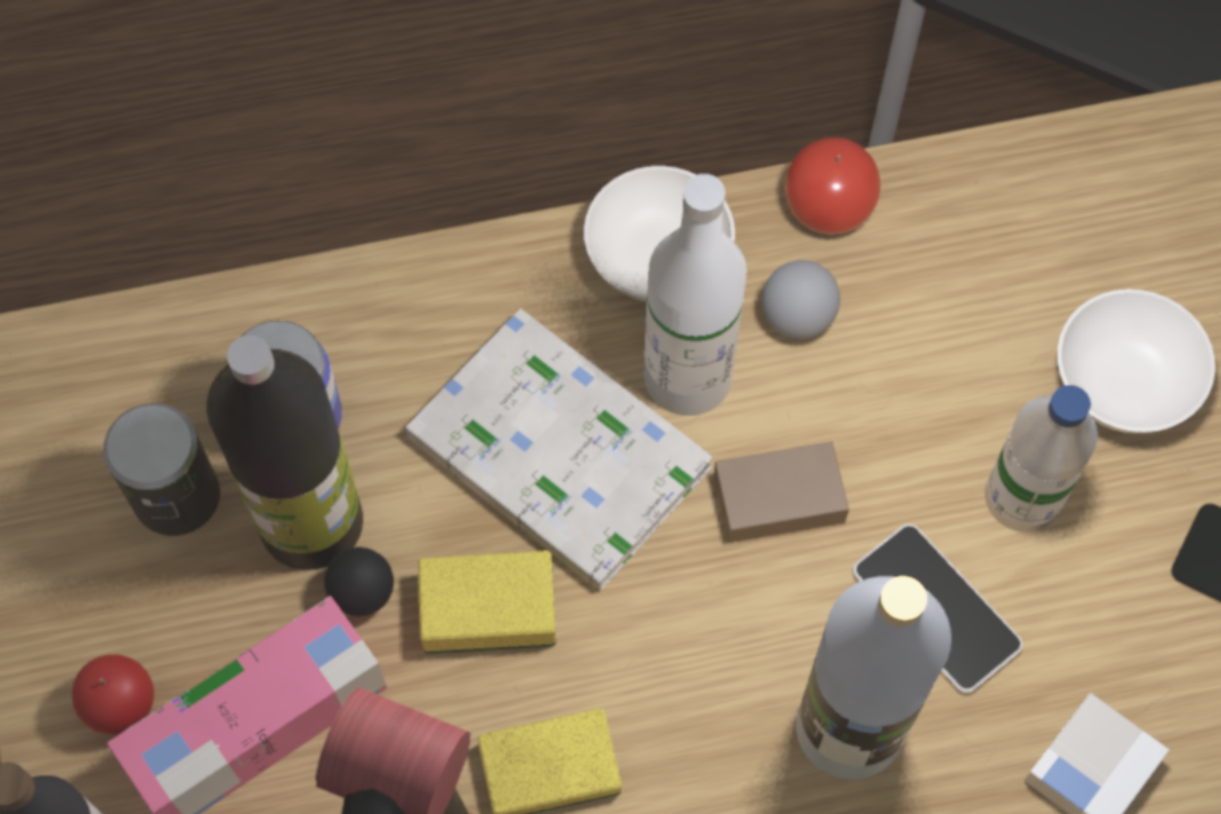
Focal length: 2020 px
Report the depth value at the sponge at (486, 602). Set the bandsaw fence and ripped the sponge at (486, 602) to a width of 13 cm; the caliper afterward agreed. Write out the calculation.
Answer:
Actual size: about 13.0 cm (as stated)
Endpoints: (419, 606), (553, 598)
Size in pixels = sqrt((553 - 419)^2 + (606 - 598)^2) = 134 px
Distance from the camera = focal length * actual size / size in pixels = 2020 * 13.0 / 134 = 196.0 cm
